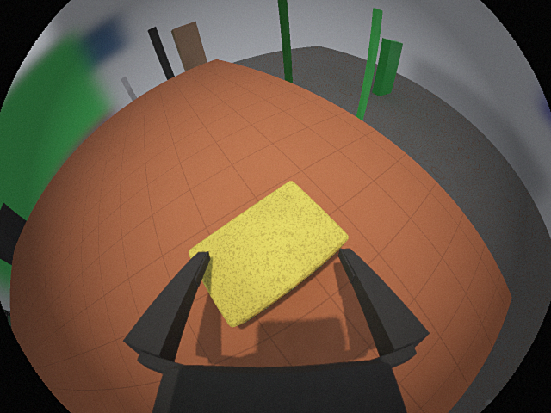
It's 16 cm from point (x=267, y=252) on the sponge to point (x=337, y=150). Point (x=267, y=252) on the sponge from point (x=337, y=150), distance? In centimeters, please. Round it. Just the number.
16
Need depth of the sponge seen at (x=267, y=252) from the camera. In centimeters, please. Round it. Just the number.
13
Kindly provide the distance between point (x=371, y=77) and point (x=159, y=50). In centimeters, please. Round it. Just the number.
182
